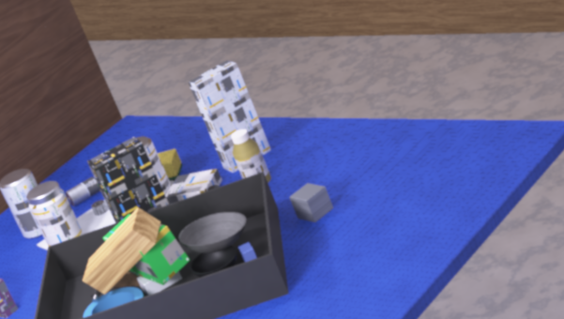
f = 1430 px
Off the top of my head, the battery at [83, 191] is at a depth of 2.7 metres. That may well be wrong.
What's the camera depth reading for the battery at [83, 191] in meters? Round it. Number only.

2.8

